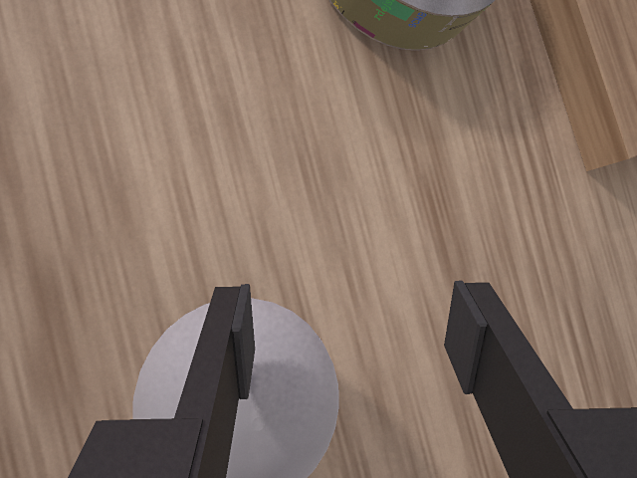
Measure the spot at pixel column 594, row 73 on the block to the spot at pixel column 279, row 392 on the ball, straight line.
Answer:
0.207 metres
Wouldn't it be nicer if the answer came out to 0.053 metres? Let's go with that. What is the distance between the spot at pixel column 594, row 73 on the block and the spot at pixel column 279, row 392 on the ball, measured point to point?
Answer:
0.207 metres
